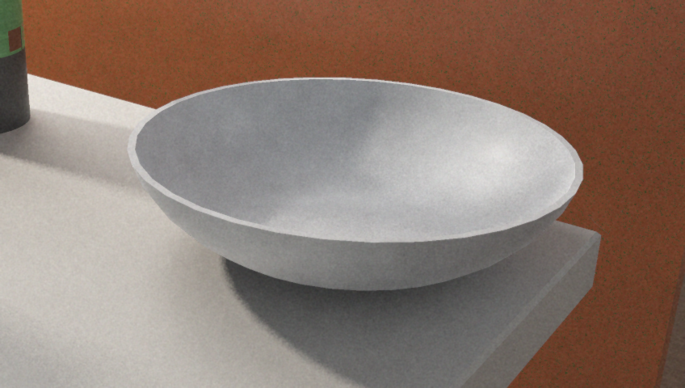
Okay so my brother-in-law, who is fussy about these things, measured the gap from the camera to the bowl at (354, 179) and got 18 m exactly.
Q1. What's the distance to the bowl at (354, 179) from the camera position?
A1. It looks closer to 0.466 m, so I'd double-check that 18 m.

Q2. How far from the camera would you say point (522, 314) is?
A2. About 0.37 m

